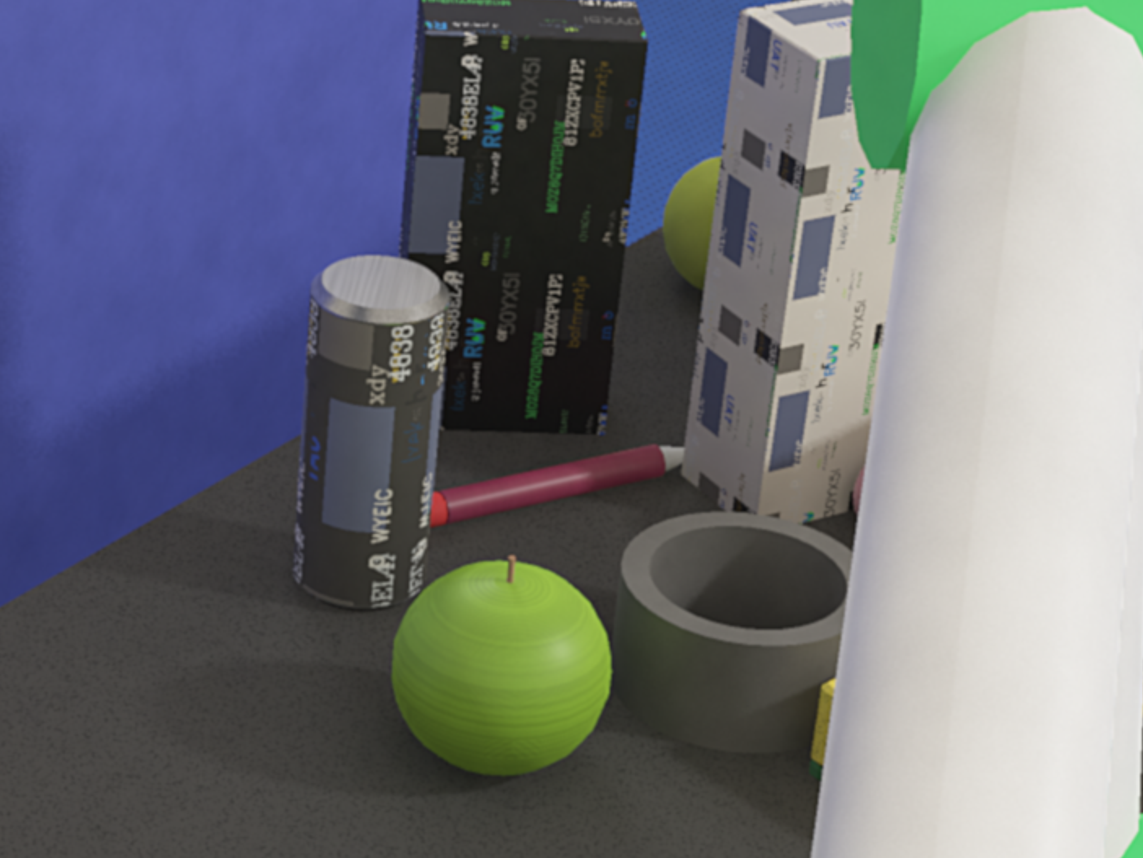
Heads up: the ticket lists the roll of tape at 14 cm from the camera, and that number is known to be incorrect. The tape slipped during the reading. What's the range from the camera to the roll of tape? About 129 cm.
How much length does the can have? About 14 cm.
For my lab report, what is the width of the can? About 5 cm.
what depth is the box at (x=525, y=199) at About 146 cm.
